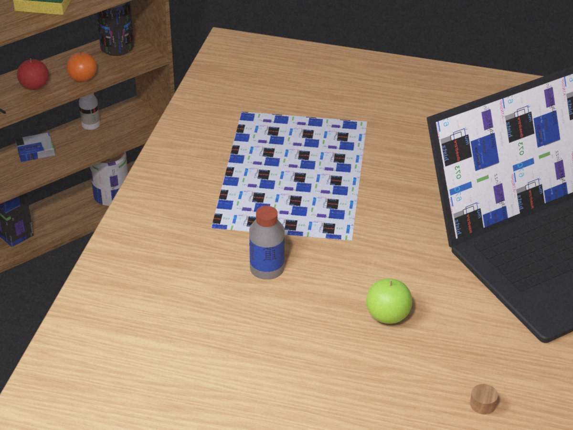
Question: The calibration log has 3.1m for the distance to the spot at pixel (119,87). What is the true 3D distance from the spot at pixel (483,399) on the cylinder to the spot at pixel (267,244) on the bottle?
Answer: 0.34m

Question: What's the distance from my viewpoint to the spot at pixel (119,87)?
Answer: 3.1m

